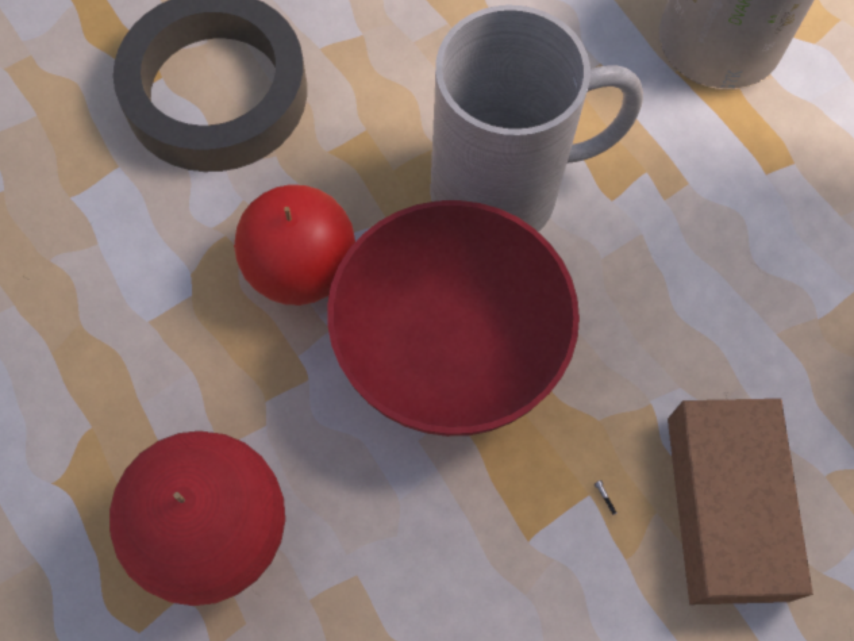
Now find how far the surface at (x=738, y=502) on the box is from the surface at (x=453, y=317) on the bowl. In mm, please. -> 171 mm
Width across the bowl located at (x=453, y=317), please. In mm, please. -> 121 mm
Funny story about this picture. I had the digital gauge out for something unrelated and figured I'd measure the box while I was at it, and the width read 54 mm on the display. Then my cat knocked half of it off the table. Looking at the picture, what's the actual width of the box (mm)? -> 54 mm
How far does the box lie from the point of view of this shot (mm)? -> 472 mm
